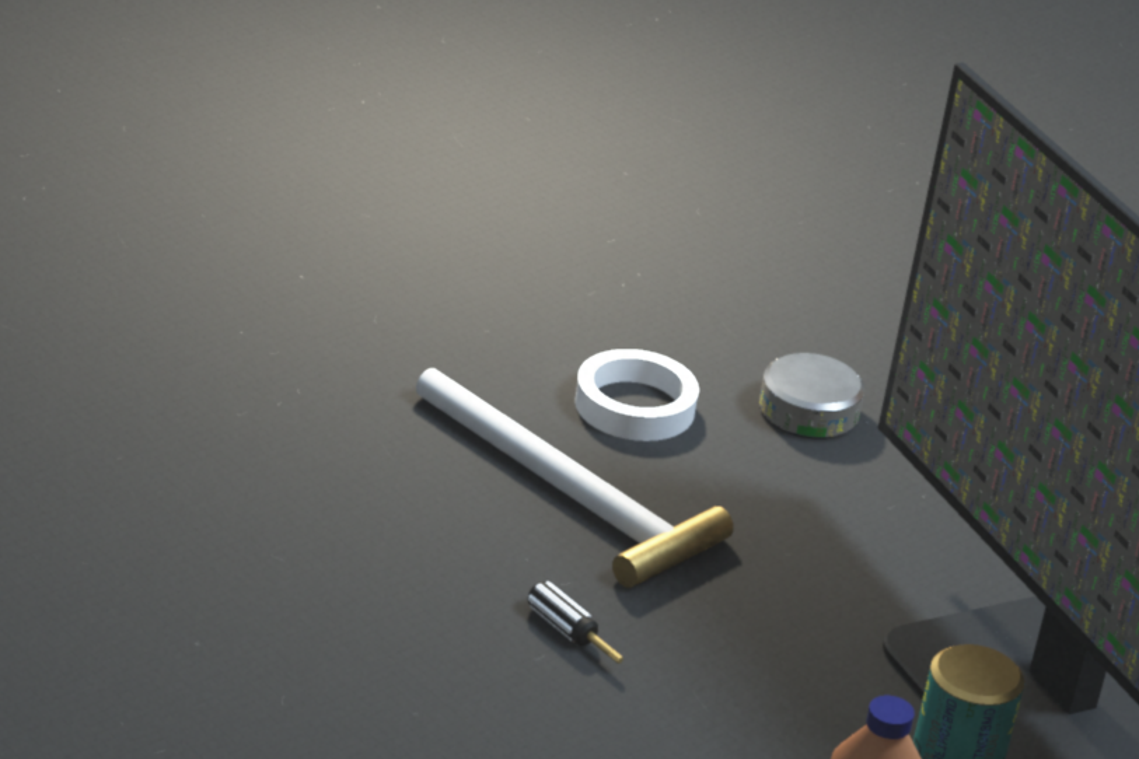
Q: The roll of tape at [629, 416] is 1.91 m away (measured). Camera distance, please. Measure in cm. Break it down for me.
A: Distance from the camera = 191.0 cm (given)
Answer: 191.0 cm
